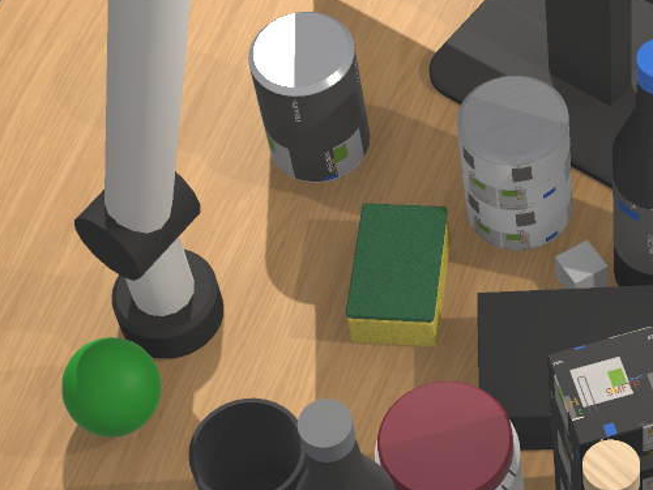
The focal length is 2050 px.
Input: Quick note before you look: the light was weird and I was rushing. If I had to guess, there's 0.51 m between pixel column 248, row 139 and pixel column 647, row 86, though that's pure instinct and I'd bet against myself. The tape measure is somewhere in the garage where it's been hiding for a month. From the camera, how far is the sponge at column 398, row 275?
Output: Roughly 1.39 m from the viewpoint.
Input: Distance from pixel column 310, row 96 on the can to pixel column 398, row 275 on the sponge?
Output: They're about 0.14 m apart.
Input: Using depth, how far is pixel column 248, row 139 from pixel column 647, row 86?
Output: Straight line: 0.38 m.
